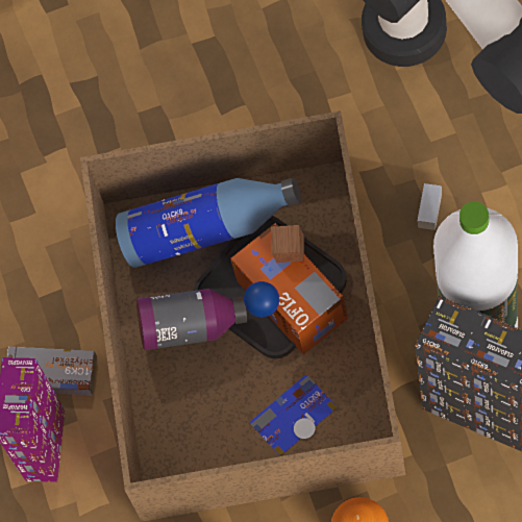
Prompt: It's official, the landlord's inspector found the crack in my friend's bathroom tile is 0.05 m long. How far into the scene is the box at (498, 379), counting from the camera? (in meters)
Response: 2.43 m.

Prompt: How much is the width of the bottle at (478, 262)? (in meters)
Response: 0.08 m.

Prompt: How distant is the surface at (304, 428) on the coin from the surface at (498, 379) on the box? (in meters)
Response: 0.3 m.

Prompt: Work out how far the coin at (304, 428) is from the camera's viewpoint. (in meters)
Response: 2.64 m.

